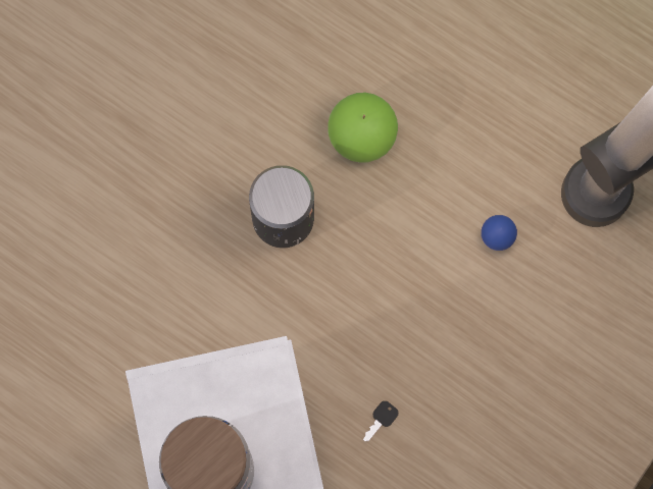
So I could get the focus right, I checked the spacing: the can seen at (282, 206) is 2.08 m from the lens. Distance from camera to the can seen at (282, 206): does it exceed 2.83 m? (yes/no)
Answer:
No
